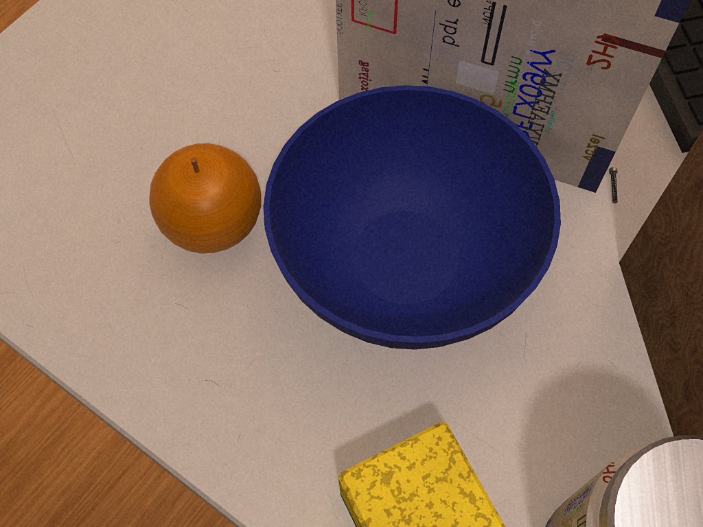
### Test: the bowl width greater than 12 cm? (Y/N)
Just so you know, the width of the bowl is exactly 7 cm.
N

